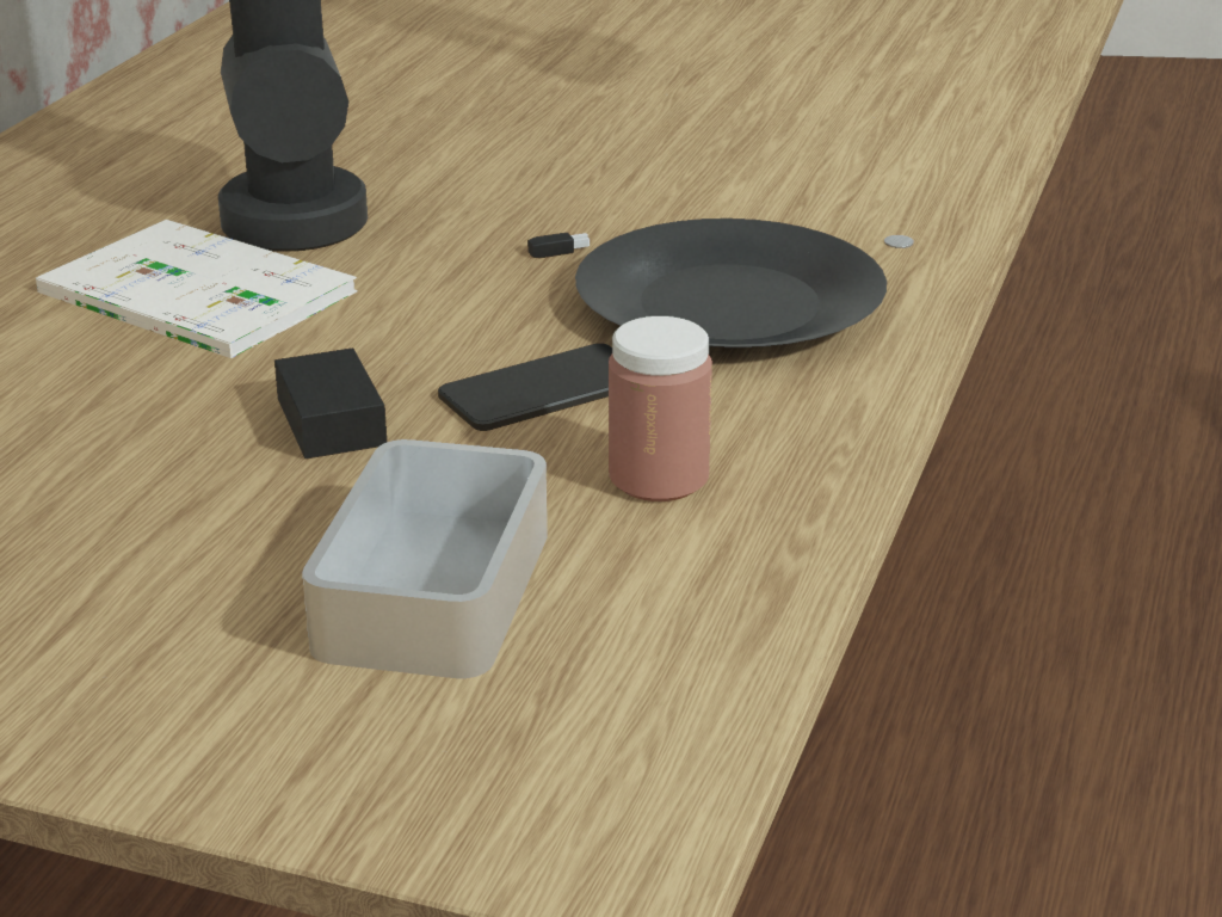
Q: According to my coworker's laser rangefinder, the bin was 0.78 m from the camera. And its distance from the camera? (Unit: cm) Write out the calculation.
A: Distance from the camera = 78.0 cm (your figure)
No estimate is needed, so the answer is 78.0 cm.
